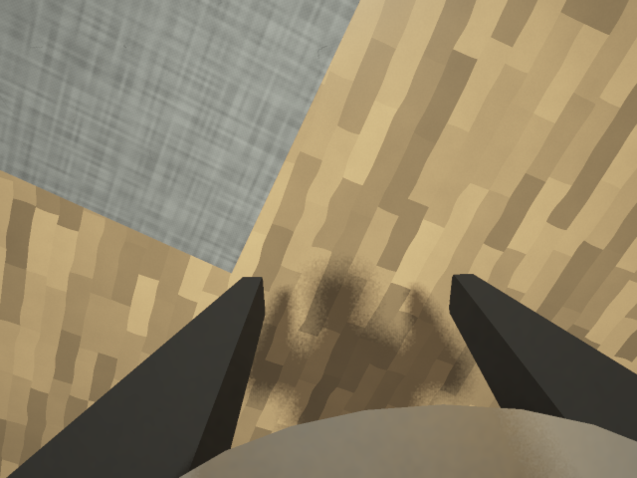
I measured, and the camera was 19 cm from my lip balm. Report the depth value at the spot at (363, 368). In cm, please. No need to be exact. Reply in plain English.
It's roughly 26 cm from the lens.
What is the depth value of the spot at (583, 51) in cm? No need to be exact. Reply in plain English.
Roughly 19 cm.
